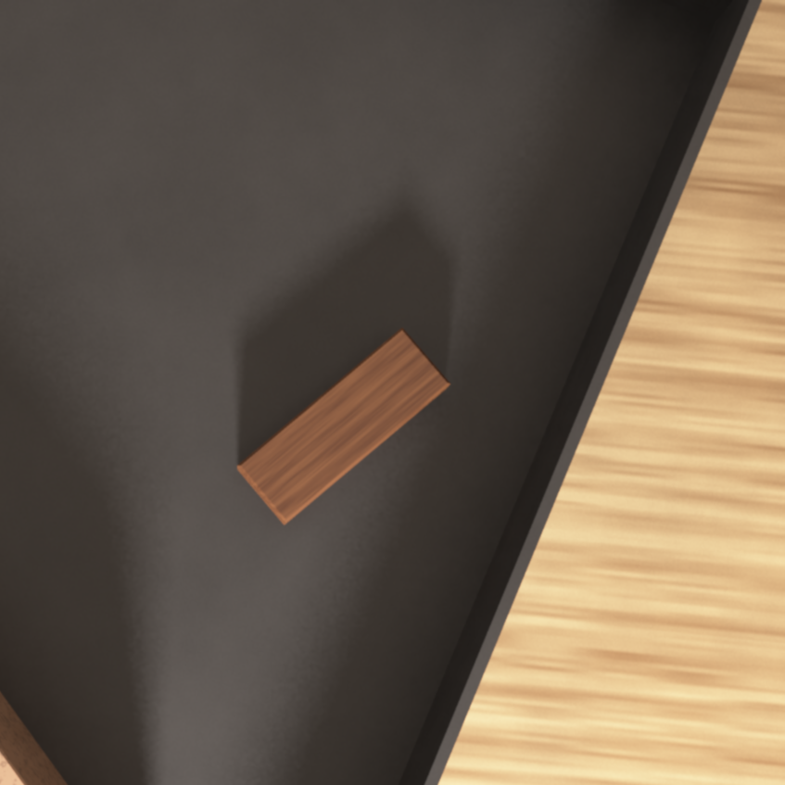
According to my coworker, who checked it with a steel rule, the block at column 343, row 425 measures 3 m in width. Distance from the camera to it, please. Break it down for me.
3 m can't be right, so I'll go by the picture.
Actual size ≈ 3.0 cm
Opposite edges: (319, 396), (367, 455)
Size in the image = sqrt((367 - 319)^2 + (455 - 396)^2) = 76 px
Focal length ≈ 1760 px
Depth = focal length * actual size / size in the image = 1760 * 3.0 / 76 = 69.5 cm
